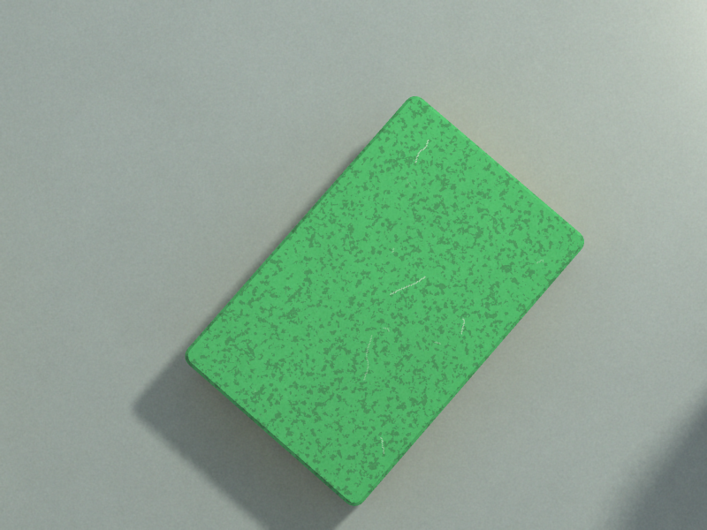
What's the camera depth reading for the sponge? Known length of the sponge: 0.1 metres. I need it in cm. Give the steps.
Actual size = 10.0 cm (as stated)
Endpoints: (267, 434), (501, 166)
Size in pixels = √((501 − 267)² + (434 − 166)²) = 356 px
Focal length ≈ 1980 px
Depth = focal length × actual size / size in pixels = 1980 × 10.0 / 356 = 55.6 cm
